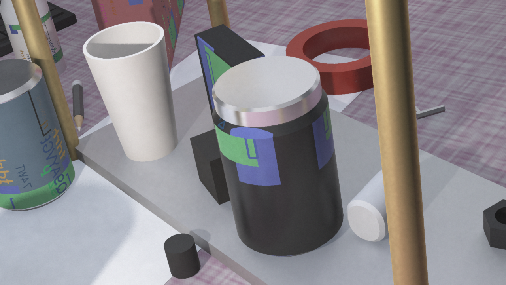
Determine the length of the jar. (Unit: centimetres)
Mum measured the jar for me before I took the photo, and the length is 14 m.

Roughly 13.9 cm. The 14 m figure must have the wrong number or unit.

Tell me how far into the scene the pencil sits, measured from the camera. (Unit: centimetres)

roughly 88 cm

